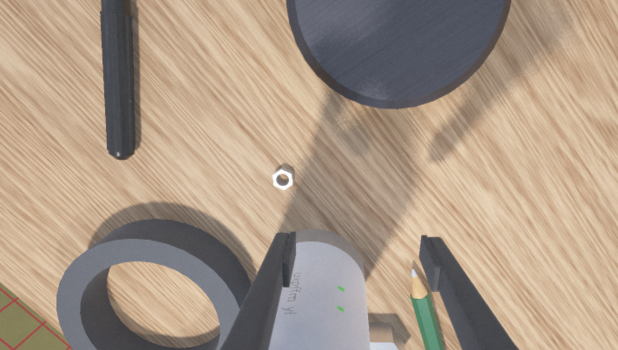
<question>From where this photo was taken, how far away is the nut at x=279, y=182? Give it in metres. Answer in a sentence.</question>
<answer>Seen from the camera, the nut at x=279, y=182 lies at a depth of 0.2 metres.</answer>
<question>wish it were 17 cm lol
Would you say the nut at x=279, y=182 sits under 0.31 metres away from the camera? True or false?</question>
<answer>true</answer>
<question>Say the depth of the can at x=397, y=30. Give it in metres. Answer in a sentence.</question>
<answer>The distance between the lens and the can at x=397, y=30 is 0.142 metres.</answer>
